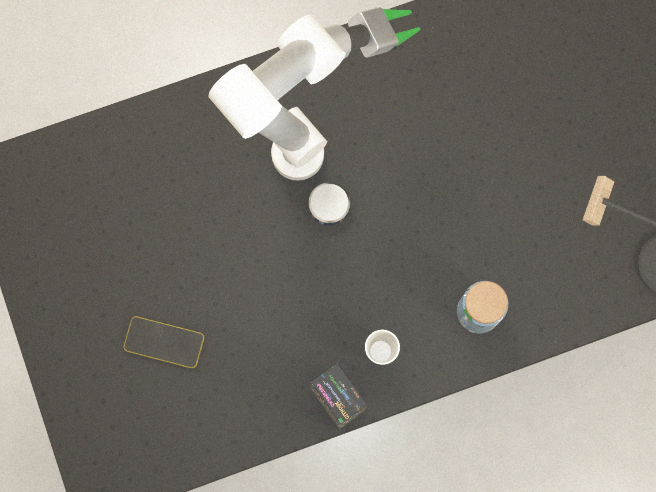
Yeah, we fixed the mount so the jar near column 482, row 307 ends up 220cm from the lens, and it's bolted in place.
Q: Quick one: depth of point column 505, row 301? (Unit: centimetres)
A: 220
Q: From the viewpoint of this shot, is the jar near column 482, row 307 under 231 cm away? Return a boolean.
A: true
